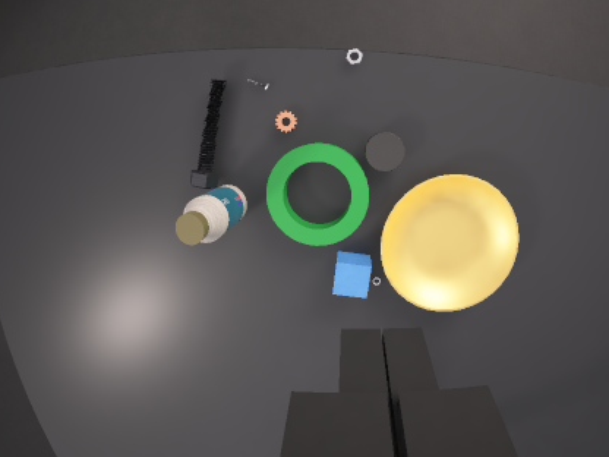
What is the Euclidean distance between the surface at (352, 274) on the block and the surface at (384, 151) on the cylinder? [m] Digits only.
0.14
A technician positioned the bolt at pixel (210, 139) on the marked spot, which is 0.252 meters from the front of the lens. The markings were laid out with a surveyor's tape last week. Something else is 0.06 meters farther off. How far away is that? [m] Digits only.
0.312
